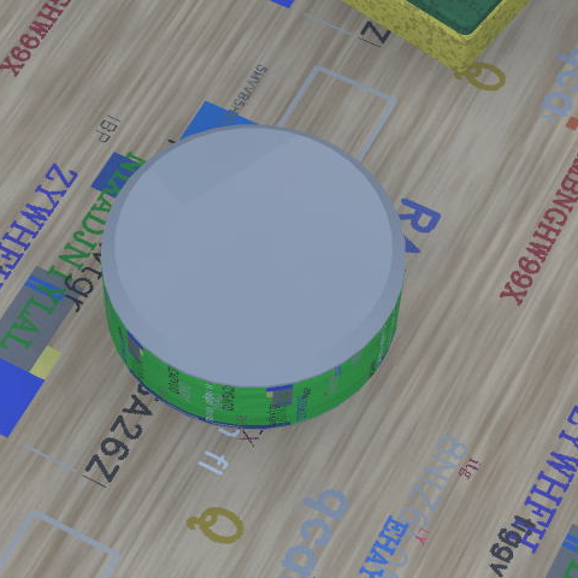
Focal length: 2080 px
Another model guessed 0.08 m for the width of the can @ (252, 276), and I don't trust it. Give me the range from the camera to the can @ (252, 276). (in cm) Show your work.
Physical span ~ 8.3 cm
Opposite edges: (102, 276), (403, 276)
Apparent span = 403 - 102 = 301 px
Depth = focal length * physical span / apparent span = 2080 * 8.3 / 301 = 57.4 cm
